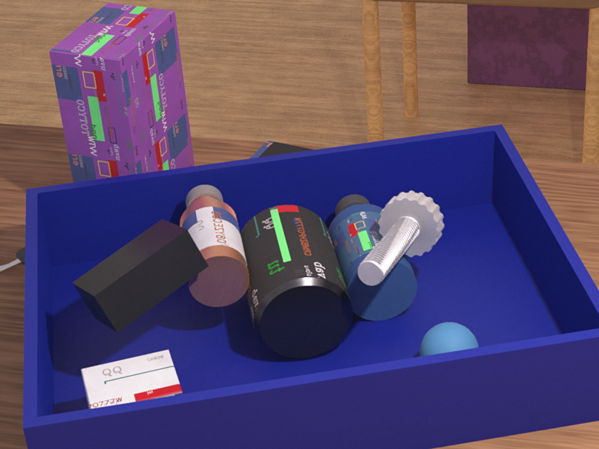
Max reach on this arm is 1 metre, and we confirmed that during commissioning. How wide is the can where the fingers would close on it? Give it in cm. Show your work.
Depth ≈ 104.6 cm
Opposite edges: (247, 294), (340, 269)
Apparent span = sqrt((340 - 247)^2 + (294 - 269)^2) = 96 px
Focal length ≈ 1410 px
True span = depth * apparent span / focal length = 104.6 * 96 / 1410 = 7.1 cm
